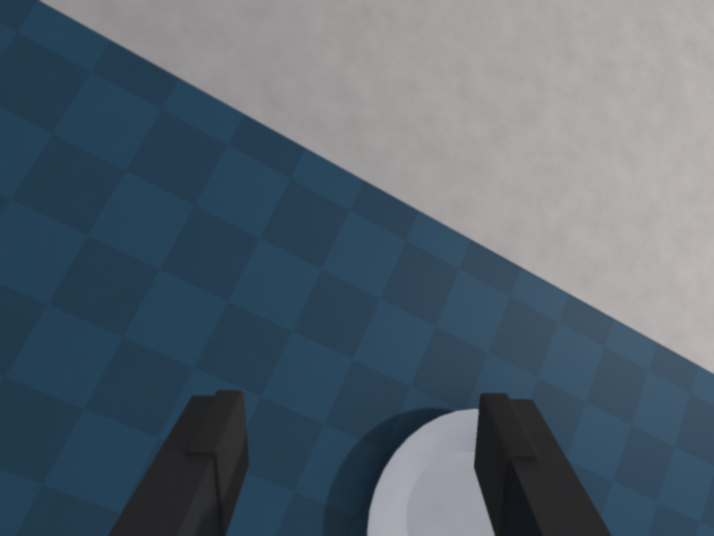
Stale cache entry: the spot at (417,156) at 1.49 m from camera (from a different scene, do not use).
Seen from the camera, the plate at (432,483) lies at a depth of 0.359 m.
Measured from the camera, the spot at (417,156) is 1.136 m away.
